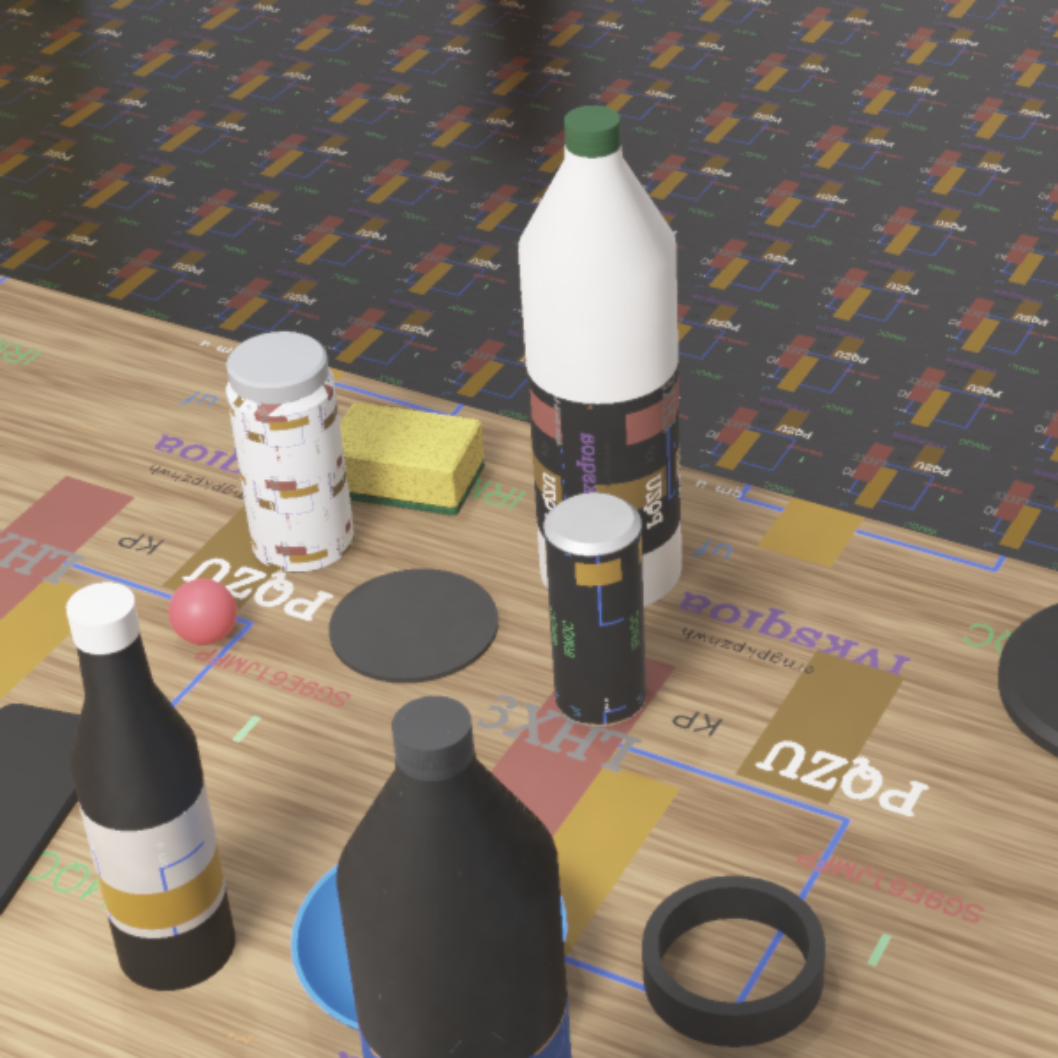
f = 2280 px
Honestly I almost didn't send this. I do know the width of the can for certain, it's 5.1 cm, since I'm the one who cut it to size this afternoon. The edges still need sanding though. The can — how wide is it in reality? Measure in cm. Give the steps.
True span = 5.1 cm (as stated)
Answer: 5.1 cm
